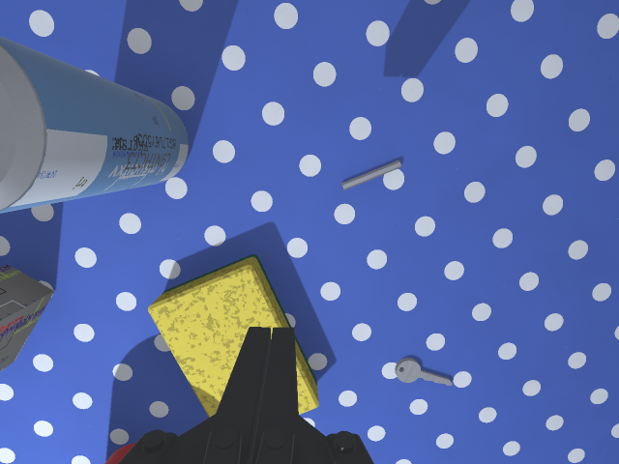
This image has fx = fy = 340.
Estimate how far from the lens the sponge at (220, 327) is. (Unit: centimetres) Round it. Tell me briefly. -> Looks like 22 cm.
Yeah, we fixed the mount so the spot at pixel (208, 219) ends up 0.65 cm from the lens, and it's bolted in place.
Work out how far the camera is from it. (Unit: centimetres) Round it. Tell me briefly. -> That 0.65 cm doesn't fit this picture. I'd estimate 23 cm.
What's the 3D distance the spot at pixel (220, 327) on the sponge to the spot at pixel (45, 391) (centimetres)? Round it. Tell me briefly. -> Approximately 15 cm.
